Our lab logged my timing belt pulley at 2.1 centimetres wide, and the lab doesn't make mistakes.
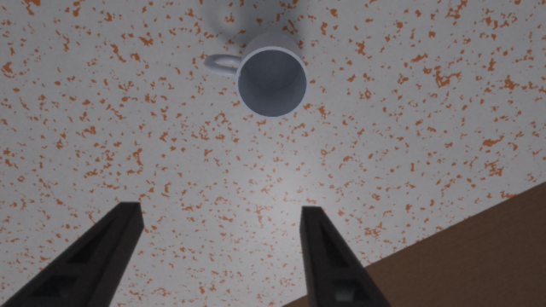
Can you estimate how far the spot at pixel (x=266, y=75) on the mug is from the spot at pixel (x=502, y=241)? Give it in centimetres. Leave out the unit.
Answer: 184.9
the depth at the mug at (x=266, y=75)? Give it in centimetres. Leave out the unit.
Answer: 41.4
